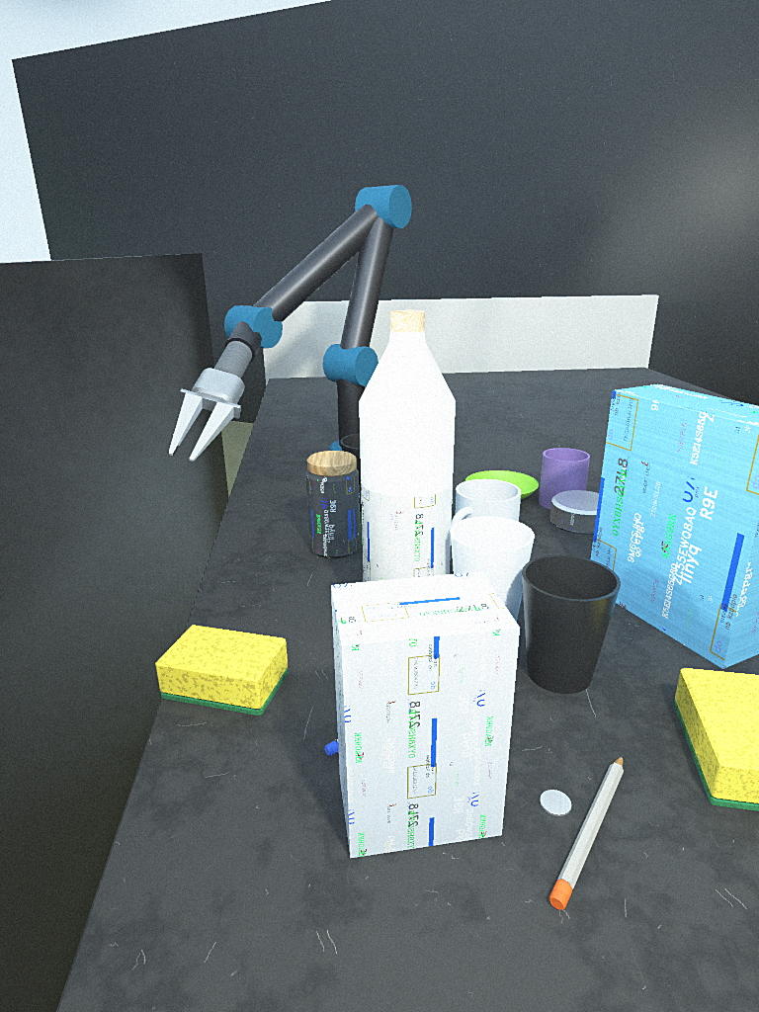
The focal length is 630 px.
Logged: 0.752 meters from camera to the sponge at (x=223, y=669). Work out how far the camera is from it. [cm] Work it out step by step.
Distance from the camera = 75.2 cm (from the question)
There's nothing to calculate: the depth is 75.2 cm.
